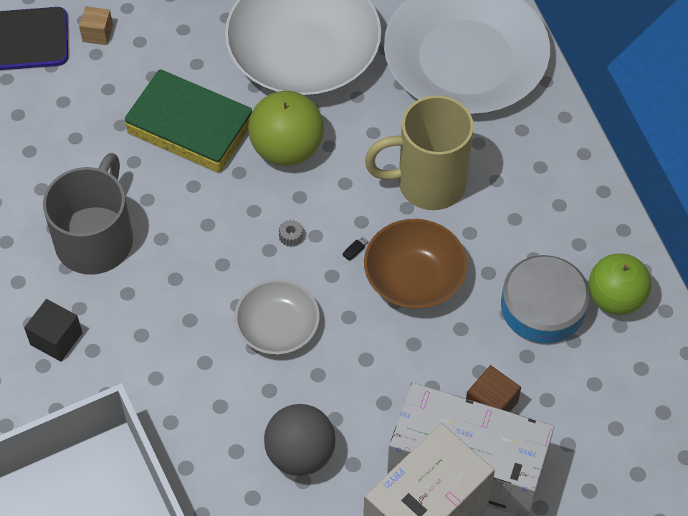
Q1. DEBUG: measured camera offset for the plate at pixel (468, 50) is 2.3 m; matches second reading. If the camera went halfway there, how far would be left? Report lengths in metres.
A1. 1.15 m

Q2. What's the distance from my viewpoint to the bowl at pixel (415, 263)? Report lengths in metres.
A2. 2.13 m

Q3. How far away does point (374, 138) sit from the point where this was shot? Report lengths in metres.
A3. 2.23 m

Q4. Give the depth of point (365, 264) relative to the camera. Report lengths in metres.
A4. 2.09 m

